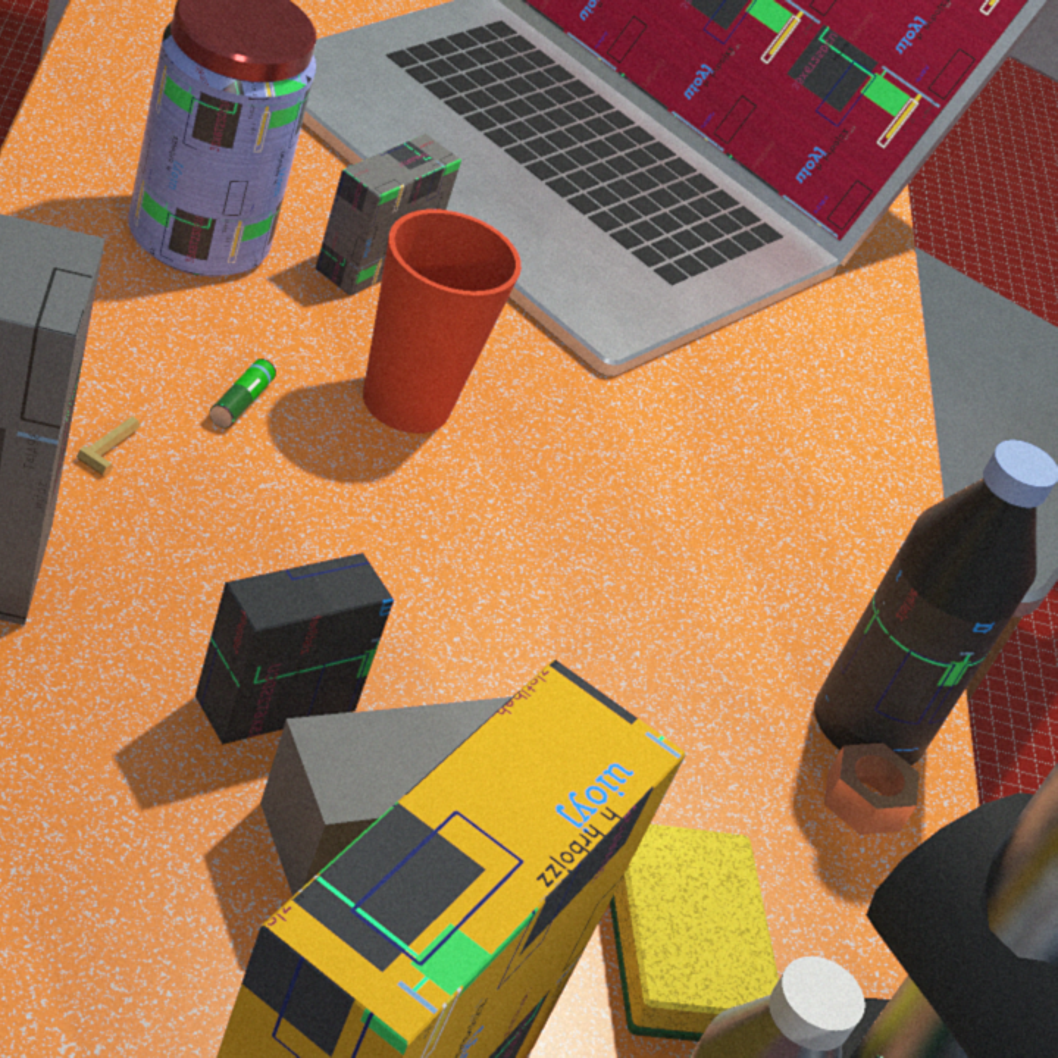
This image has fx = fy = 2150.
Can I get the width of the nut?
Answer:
I'd estimate 4.3 cm.
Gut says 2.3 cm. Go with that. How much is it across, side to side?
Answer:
Roughly 4.3 cm.
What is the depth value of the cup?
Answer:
109.8 cm, roughly.
